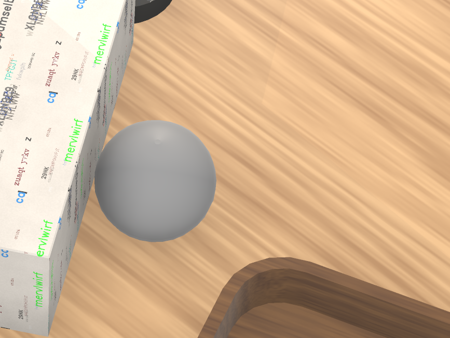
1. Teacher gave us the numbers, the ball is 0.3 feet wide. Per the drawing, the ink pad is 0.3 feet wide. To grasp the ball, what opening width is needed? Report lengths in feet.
0.3 feet
